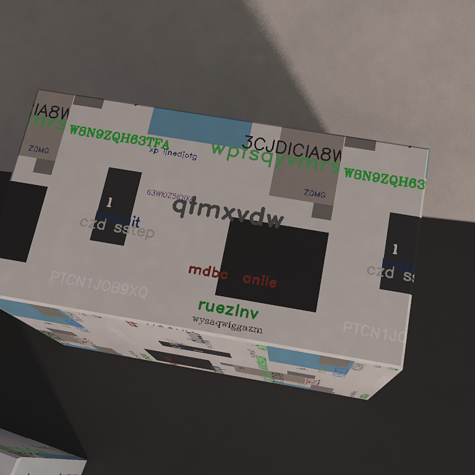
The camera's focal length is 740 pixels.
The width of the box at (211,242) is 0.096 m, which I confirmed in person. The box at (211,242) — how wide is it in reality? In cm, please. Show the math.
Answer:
True span ~ 9.6 cm, as given
Answer: 9.6 cm
